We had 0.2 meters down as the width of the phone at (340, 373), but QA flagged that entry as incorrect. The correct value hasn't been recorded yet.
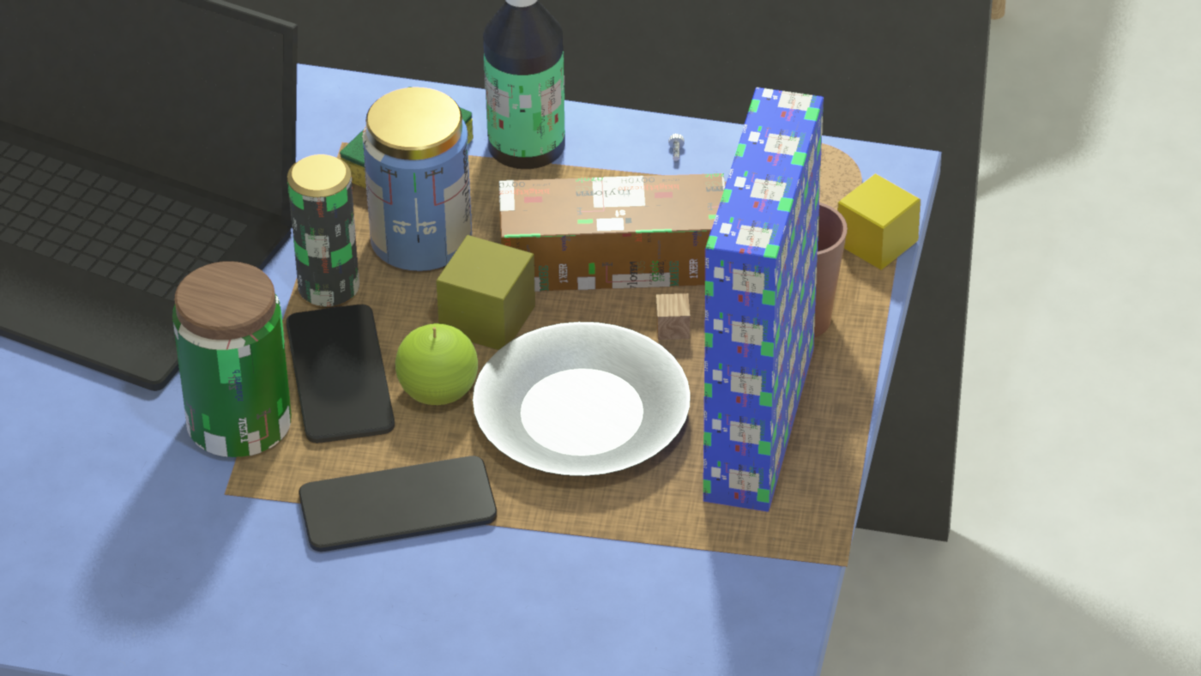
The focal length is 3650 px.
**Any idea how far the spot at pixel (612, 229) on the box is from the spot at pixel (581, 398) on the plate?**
Somewhere around 0.16 meters.

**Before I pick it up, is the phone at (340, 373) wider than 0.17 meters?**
no

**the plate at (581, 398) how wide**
0.18 meters

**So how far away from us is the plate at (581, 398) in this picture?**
3.04 meters from the camera.

